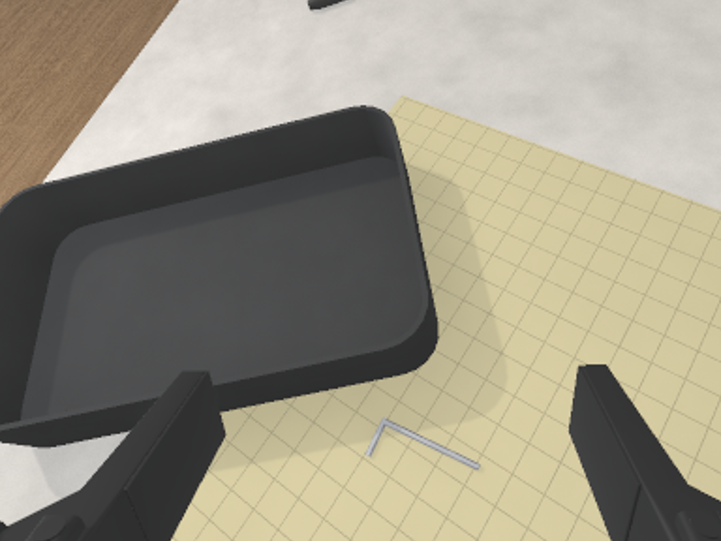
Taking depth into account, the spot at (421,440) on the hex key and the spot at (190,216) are 19.9 cm apart.
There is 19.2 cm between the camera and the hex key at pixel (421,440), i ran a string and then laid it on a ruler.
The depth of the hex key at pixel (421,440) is 19.2 cm.
